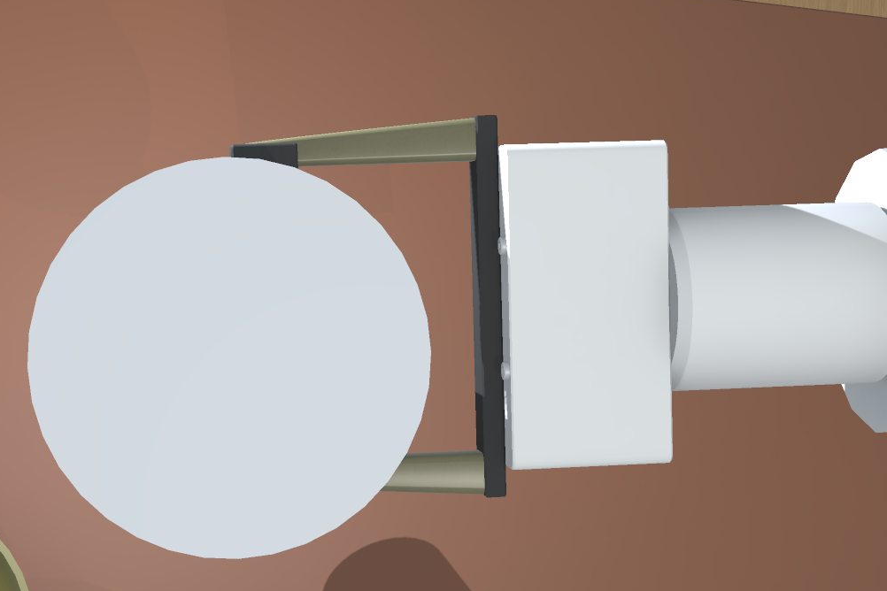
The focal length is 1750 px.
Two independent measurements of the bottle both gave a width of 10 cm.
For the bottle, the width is 10 cm.
